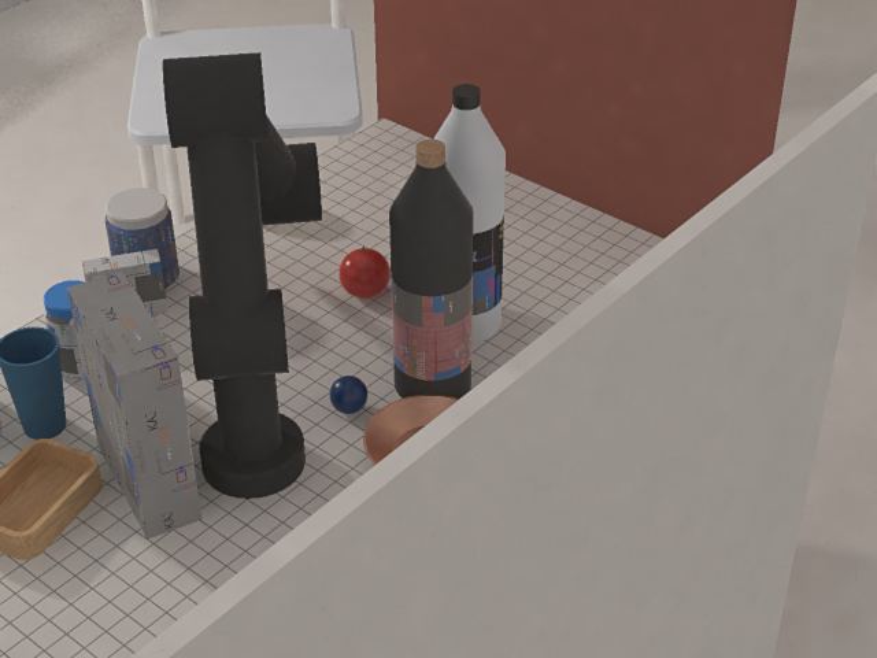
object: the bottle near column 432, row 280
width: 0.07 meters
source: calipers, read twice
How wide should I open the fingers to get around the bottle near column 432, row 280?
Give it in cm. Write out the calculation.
Actual span = 7.0 cm (from the question)
There's nothing to calculate: the width is 7.0 cm.
